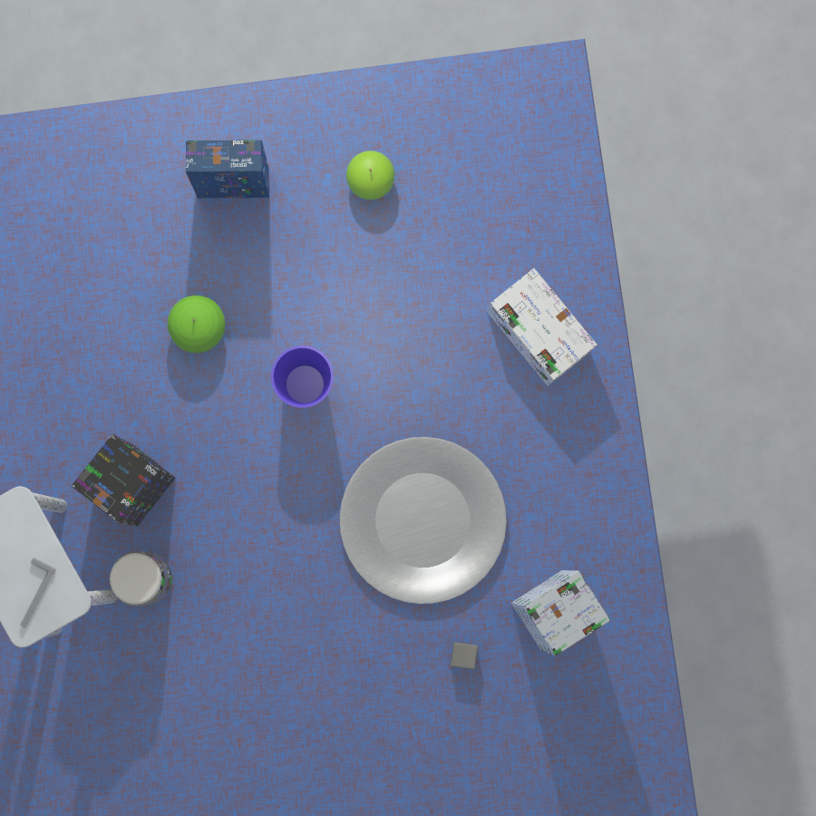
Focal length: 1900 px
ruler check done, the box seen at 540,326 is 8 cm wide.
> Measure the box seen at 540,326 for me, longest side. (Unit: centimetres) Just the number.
13
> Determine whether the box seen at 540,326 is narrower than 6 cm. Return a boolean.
False
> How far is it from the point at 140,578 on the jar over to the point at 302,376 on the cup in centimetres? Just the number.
34
